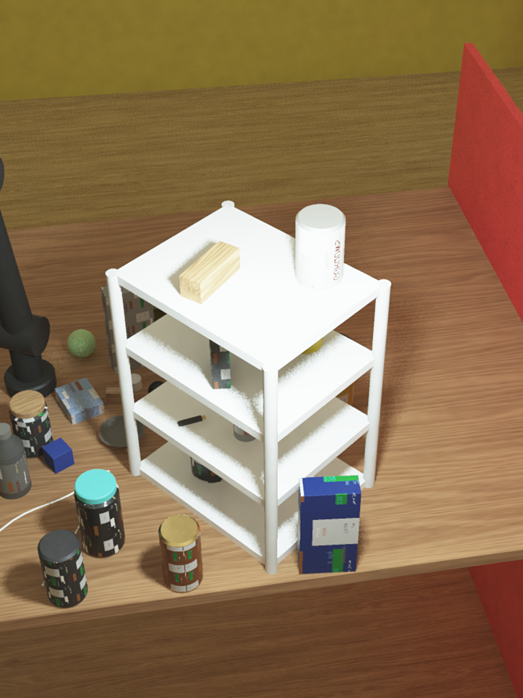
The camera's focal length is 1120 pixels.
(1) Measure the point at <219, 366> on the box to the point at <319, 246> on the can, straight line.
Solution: About 0.24 m
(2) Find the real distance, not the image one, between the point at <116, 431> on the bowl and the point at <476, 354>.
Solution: About 0.74 m
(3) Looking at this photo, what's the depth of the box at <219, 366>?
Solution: About 1.71 m
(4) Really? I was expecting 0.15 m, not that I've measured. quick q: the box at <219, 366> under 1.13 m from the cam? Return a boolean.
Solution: False
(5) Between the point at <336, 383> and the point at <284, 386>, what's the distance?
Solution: About 0.08 m
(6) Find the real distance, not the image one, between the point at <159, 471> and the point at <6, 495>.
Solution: About 0.27 m
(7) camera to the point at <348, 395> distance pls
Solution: About 2.1 m
